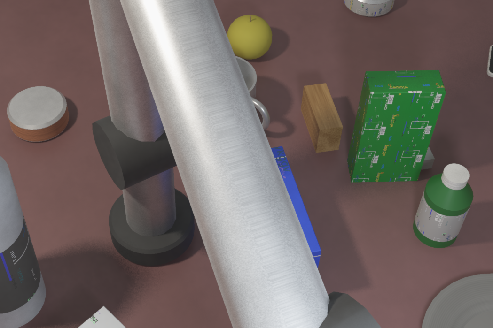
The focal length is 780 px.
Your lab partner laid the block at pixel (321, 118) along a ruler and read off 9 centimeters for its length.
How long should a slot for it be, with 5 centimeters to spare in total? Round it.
14 centimeters
